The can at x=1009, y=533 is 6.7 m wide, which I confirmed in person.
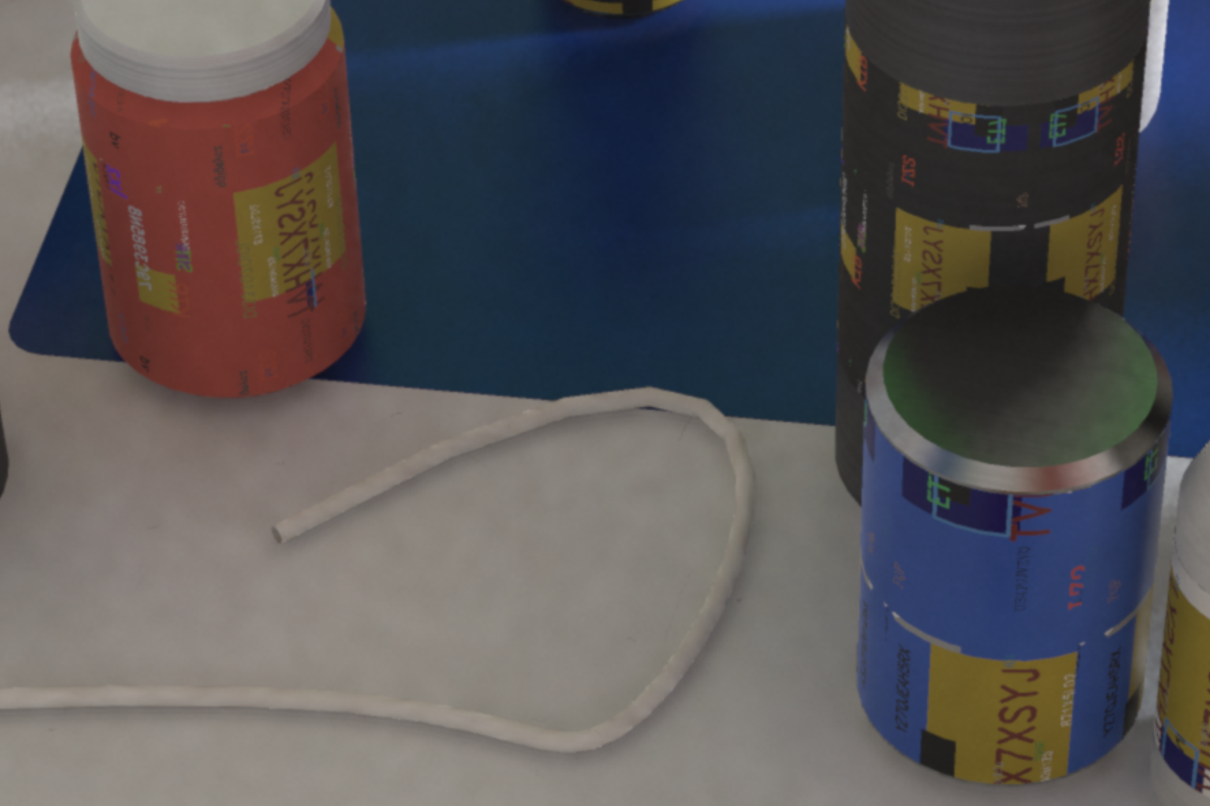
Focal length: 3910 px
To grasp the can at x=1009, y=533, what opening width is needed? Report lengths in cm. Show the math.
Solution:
6.7 m can't be right, so I'll go by the picture.
Distance ≈ 95.5 cm
Opposite edges: (860, 531), (1156, 540)
Apparent size = sqrt((1156 - 860)^2 + (540 - 531)^2) = 296 px
Actual size = distance * apparent size / focal length = 95.5 * 296 / 3910 = 7.2 cm
